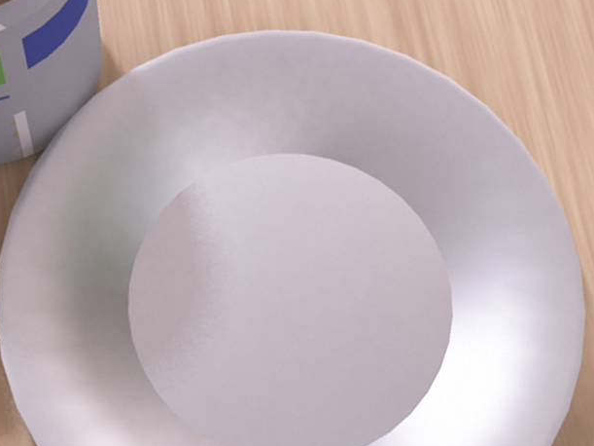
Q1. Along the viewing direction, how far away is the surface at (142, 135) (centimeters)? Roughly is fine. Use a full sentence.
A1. The range from the camera to the surface at (142, 135) is 46 cm.

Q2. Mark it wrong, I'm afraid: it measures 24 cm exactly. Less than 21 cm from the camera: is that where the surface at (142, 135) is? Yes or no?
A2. no

